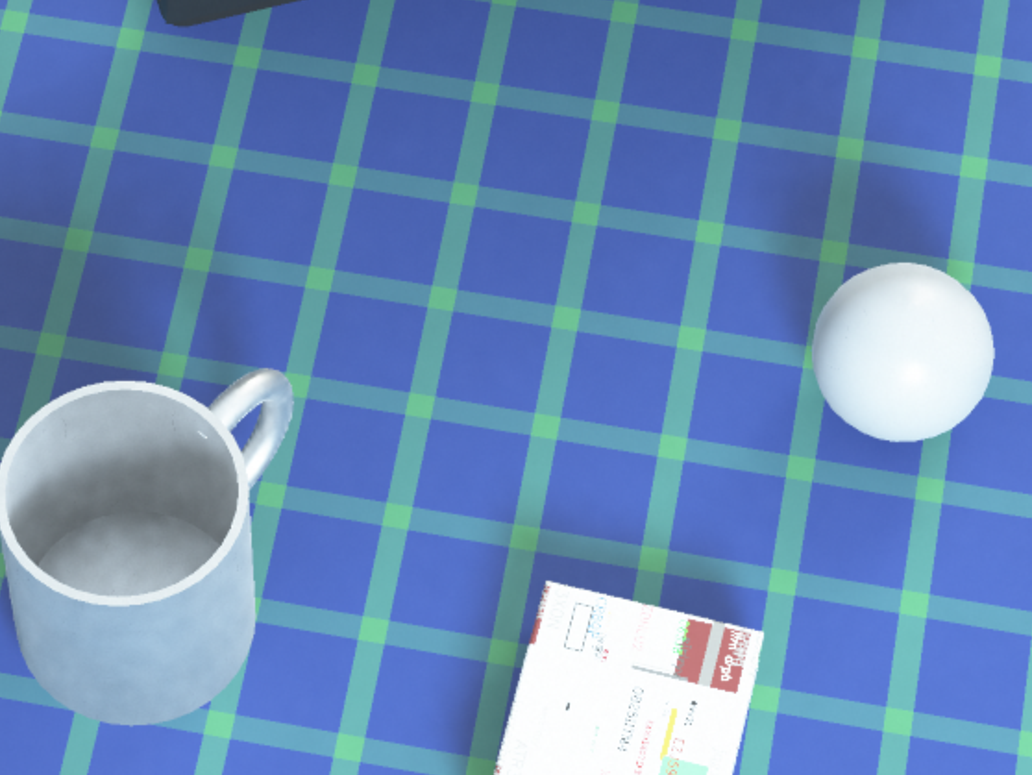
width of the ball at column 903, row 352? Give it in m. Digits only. 0.06
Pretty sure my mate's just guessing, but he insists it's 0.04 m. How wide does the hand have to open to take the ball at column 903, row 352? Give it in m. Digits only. 0.06
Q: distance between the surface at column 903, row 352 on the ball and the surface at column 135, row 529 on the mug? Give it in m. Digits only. 0.25
